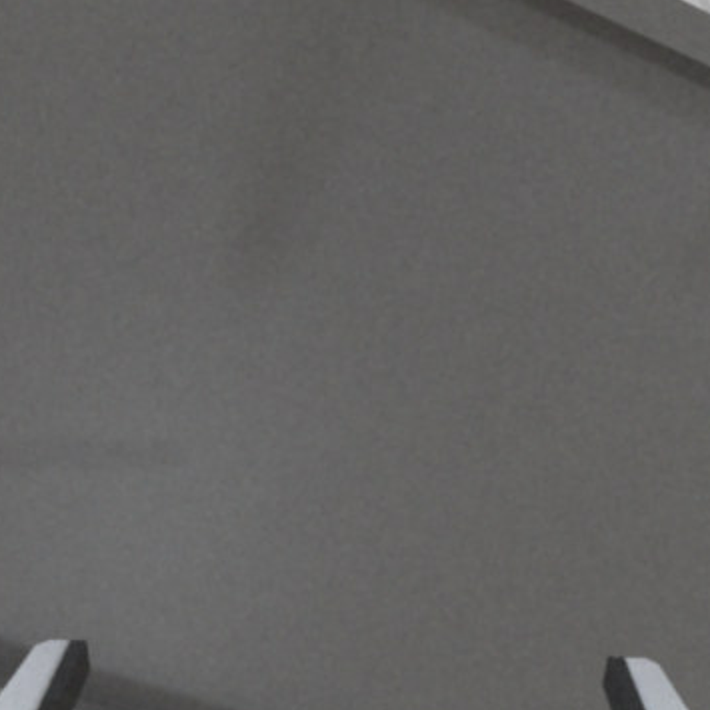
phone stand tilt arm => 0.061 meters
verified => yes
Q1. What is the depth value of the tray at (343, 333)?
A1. 0.155 meters

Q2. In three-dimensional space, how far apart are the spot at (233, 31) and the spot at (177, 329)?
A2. 0.056 meters

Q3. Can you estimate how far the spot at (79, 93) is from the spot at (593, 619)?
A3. 0.153 meters

